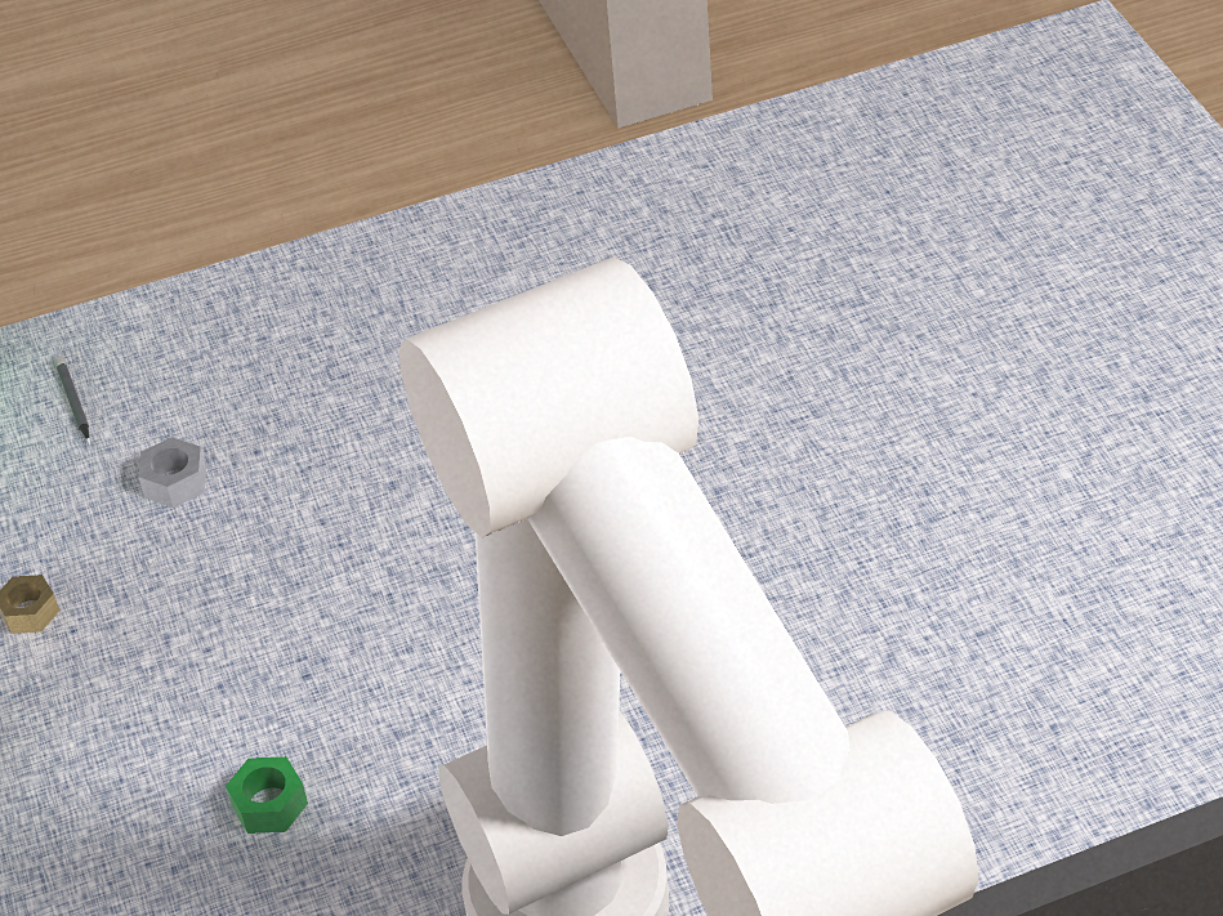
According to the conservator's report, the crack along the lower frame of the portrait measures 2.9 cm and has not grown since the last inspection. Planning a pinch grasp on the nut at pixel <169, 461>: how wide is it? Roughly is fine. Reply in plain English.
The span of the nut at pixel <169, 461> from edge to edge is 4 cm.
